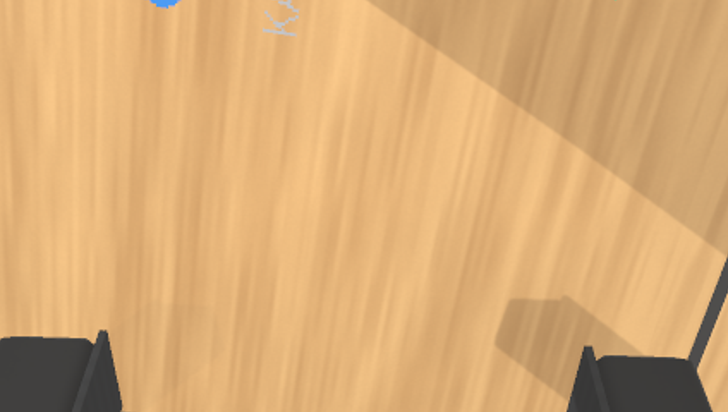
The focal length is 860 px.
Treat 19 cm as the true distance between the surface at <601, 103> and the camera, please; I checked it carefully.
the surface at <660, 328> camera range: 22 cm
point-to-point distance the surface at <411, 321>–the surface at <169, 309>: 6 cm
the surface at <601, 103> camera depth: 19 cm
